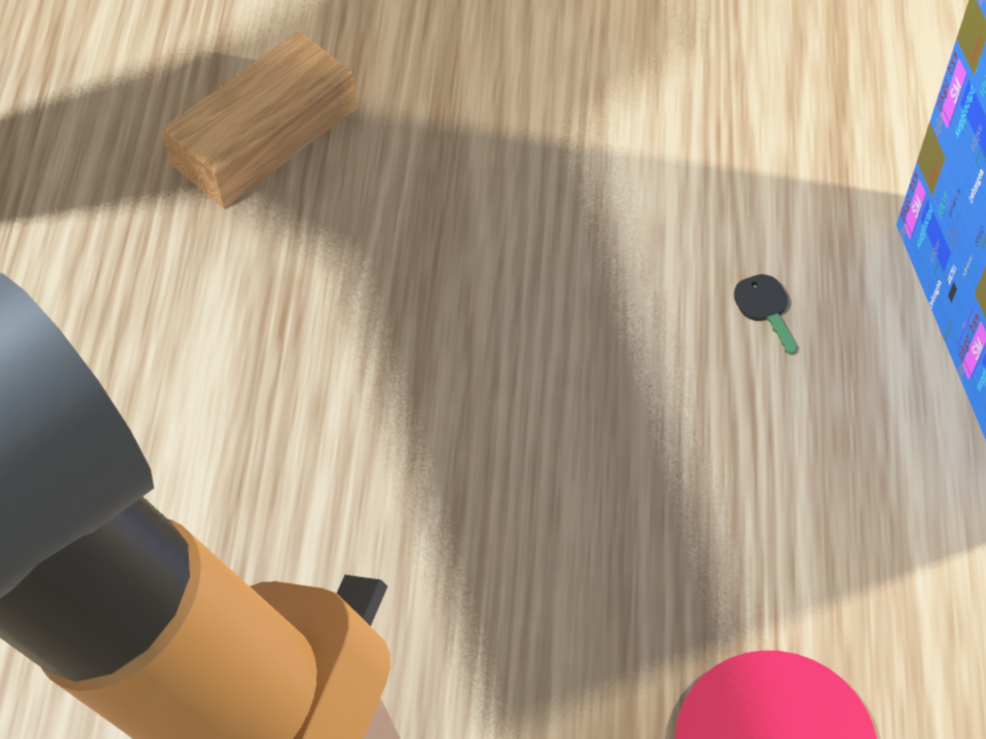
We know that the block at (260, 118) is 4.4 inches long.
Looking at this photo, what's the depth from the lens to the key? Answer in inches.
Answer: 36.3 inches from the camera.
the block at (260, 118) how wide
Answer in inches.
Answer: 2.2 inches wide.
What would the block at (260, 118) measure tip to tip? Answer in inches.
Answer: Using the given value, 4.4 inches.
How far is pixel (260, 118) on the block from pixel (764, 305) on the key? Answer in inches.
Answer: It comes to 12.1 inches.
